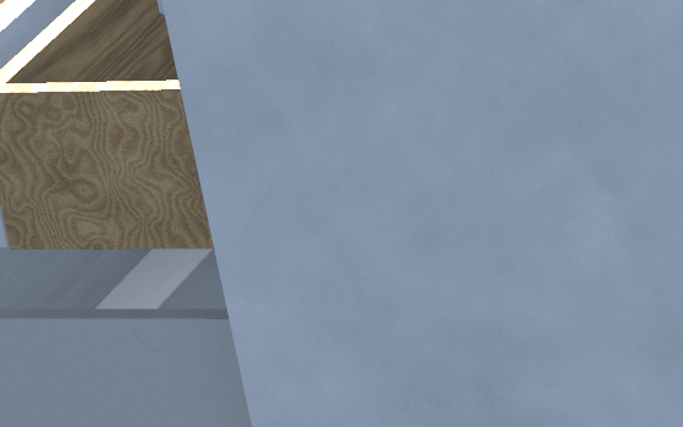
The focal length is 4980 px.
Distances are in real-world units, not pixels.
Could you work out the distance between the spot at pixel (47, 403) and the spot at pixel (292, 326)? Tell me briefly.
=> Roughly 0.12 m in a straight line.
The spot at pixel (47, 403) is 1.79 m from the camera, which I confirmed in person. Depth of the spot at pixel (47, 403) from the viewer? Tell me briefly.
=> Using the given value, 1.79 m.
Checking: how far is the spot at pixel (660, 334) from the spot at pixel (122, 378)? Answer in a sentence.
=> I get 0.22 m.
